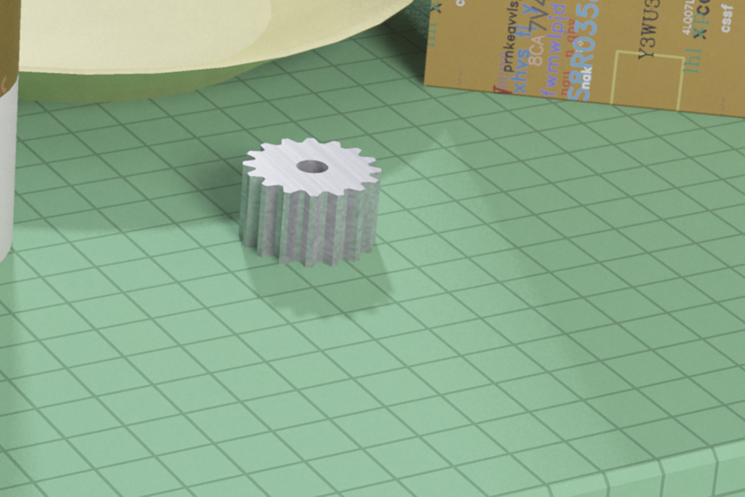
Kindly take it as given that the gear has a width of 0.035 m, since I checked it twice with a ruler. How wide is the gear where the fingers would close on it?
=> 0.035 m
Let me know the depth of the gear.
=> About 0.877 m
